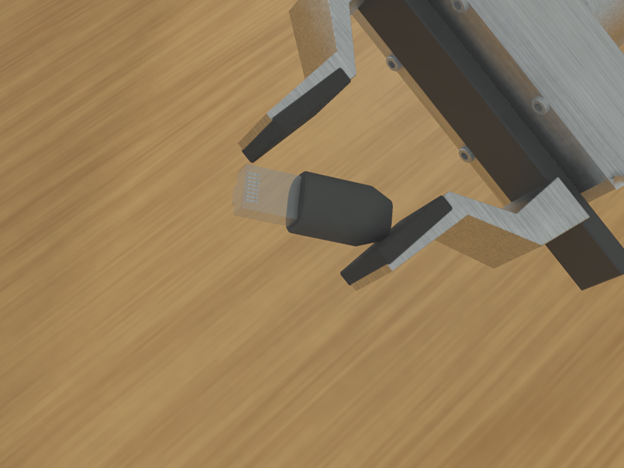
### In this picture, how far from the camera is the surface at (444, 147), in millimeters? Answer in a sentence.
I'd say 468 mm.

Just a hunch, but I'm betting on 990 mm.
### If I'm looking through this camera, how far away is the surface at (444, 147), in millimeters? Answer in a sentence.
It's about 468 mm away.

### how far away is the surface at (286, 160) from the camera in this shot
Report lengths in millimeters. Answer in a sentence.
The depth is 466 mm.

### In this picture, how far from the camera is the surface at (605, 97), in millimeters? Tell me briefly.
About 321 mm.

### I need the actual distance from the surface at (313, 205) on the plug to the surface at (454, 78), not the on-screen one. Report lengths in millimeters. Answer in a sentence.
The distance is about 58 mm.

